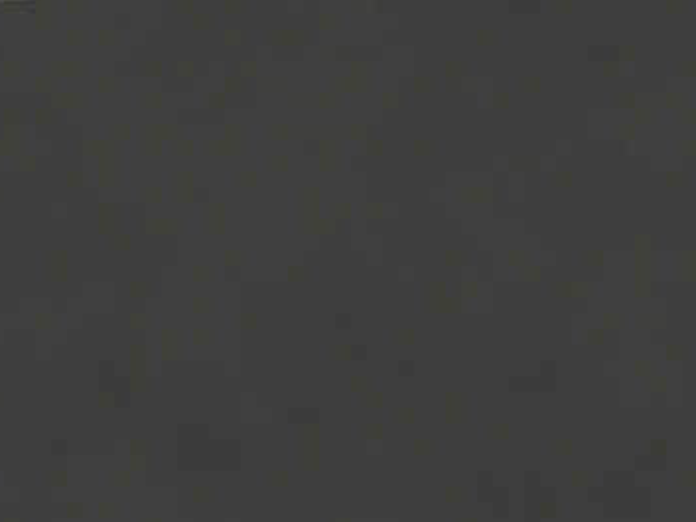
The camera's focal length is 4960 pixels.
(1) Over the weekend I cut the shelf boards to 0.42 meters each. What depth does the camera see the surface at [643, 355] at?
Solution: I'd say 2.01 meters.
